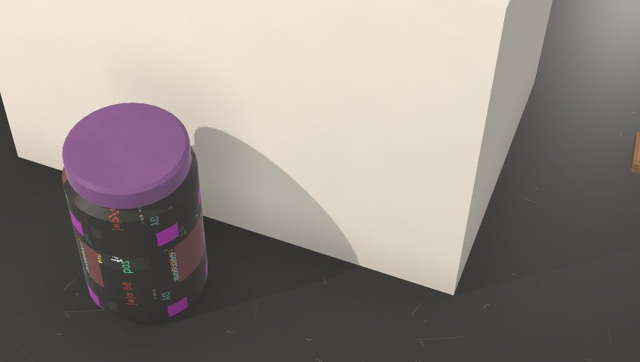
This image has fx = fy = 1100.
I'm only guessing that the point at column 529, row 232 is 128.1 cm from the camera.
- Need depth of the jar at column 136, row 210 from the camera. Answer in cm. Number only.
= 56.6
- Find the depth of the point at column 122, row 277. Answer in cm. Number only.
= 60.2
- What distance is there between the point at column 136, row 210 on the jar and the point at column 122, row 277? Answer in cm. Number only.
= 5.4
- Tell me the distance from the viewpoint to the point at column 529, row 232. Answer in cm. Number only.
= 69
